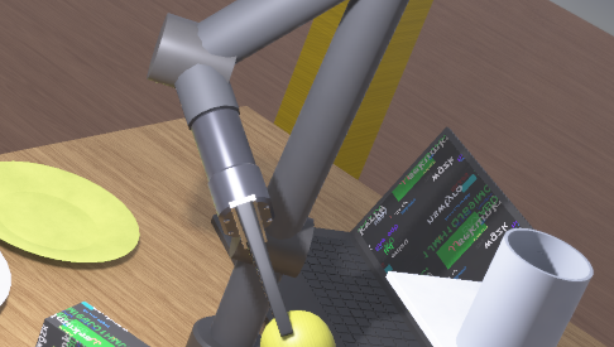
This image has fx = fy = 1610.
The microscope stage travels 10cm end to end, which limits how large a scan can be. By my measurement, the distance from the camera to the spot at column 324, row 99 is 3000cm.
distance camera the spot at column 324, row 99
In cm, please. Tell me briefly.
It looks closer to 161cm, so I'd double-check that 3000cm.
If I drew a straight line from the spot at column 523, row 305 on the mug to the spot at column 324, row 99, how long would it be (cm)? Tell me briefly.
The distance is about 38cm.
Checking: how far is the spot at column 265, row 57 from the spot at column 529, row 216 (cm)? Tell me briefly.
91cm
